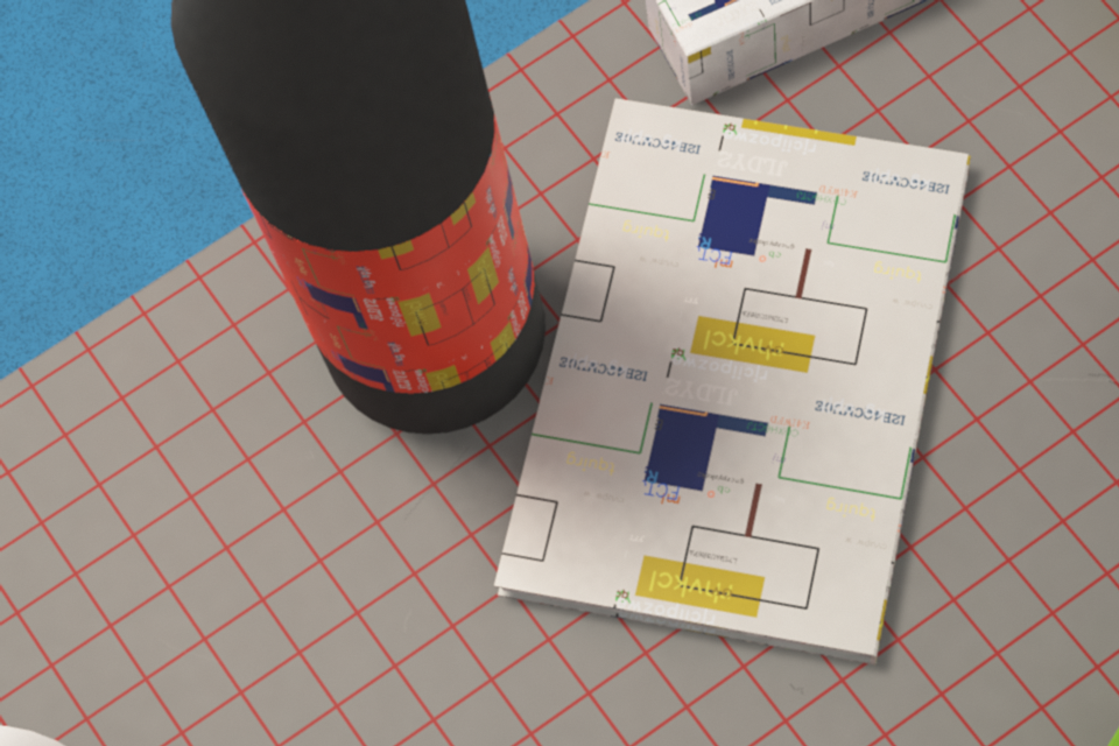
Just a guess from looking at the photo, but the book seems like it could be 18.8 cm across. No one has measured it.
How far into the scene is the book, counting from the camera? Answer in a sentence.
I'd estimate 89.6 cm.
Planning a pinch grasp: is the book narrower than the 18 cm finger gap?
yes
